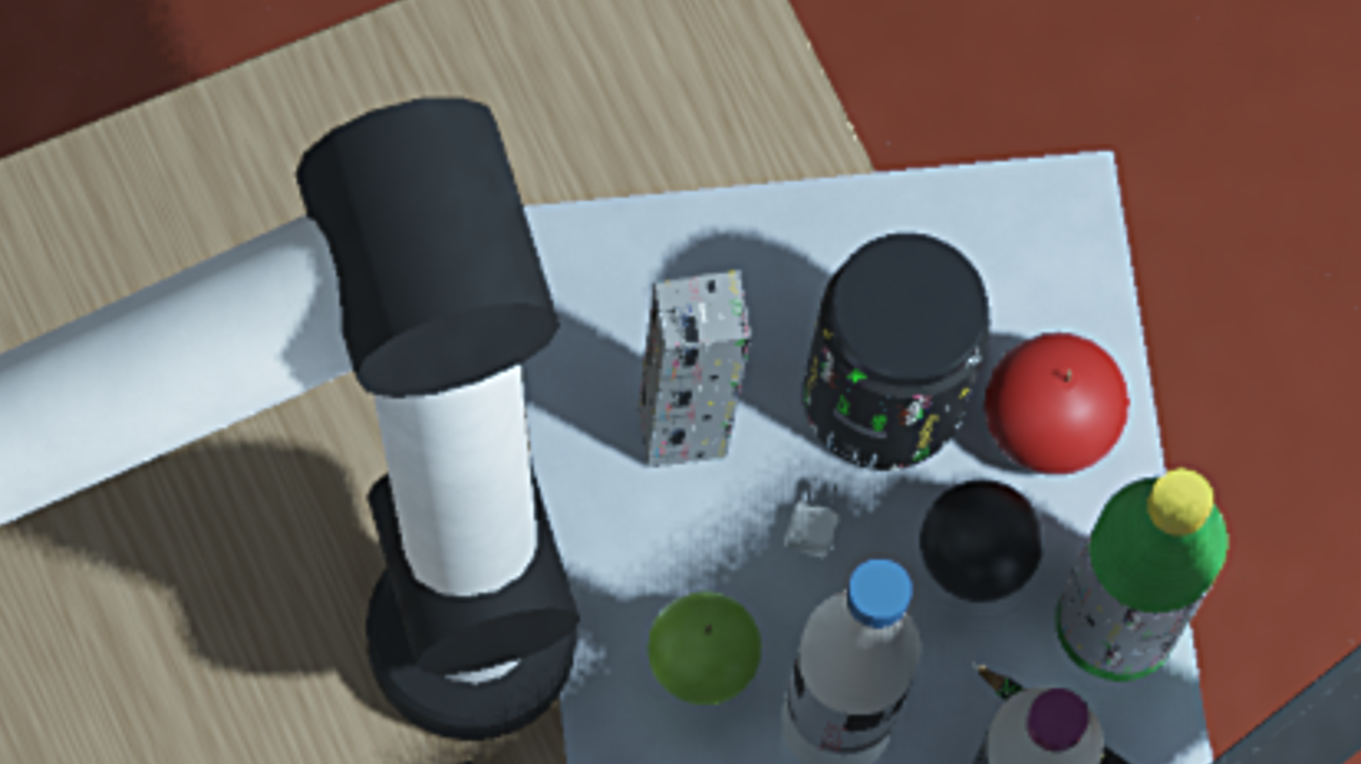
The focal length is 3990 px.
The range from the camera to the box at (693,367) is 205 cm.
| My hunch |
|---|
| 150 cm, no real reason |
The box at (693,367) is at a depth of 205 cm.
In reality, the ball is 6 cm wide.
